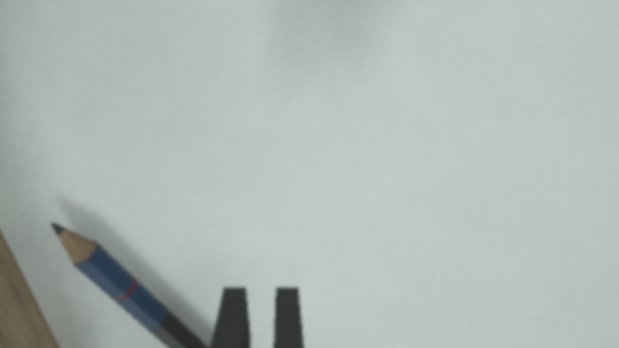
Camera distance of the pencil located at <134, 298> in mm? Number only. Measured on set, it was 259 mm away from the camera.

259

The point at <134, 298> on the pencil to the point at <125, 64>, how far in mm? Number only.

109

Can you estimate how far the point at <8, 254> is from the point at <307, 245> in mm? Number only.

129

